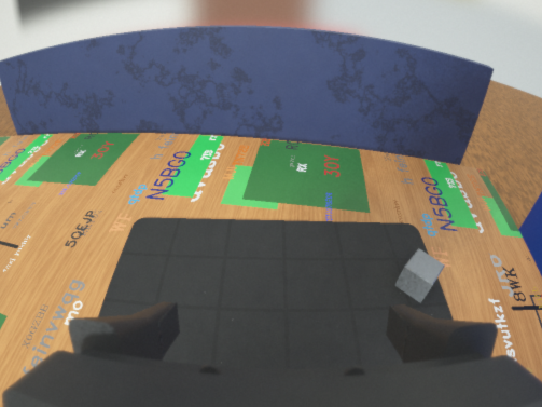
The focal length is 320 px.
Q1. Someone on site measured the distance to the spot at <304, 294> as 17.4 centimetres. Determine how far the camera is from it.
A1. 17.4 centimetres

